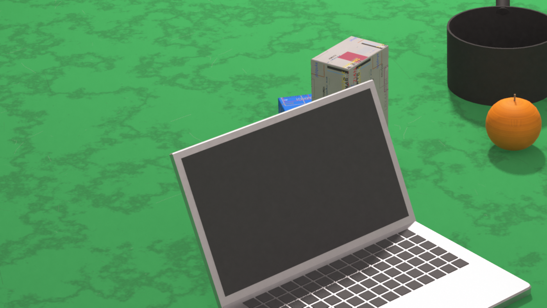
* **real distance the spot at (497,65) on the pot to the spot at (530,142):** 0.17 m
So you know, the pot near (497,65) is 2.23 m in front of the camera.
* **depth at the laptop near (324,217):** 1.86 m
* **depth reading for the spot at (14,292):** 1.84 m
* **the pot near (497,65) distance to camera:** 2.23 m
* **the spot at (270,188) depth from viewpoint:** 1.83 m
